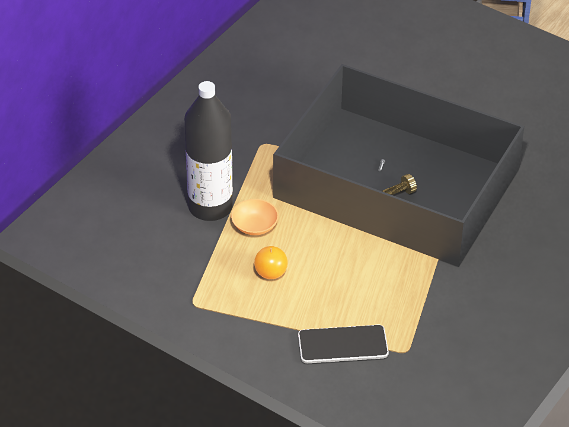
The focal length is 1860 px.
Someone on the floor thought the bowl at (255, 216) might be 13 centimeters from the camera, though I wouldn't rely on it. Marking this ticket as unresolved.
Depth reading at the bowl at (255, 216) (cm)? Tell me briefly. Close to 365 centimeters.
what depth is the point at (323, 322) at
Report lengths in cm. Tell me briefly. Estimated at 346 centimeters.
